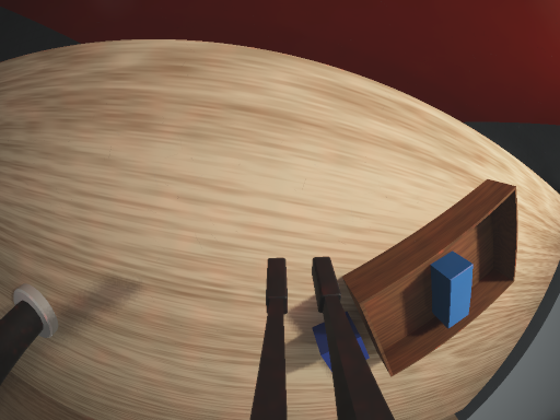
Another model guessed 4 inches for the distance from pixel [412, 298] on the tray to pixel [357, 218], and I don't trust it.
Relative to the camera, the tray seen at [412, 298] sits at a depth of 10 inches.
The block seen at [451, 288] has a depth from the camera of 8 inches.
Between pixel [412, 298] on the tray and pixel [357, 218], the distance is 6 inches.
